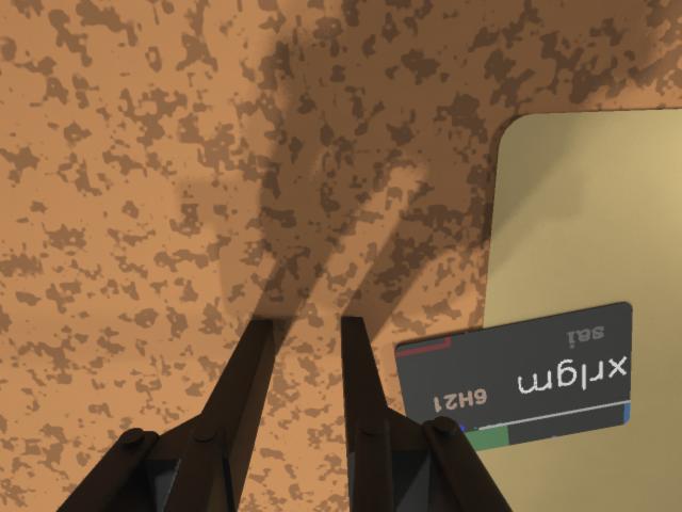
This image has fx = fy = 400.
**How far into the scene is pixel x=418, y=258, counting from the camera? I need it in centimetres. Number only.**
13.6

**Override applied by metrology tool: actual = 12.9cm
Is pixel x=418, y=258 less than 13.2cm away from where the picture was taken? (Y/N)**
Y.

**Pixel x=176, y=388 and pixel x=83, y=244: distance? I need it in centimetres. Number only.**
5.8

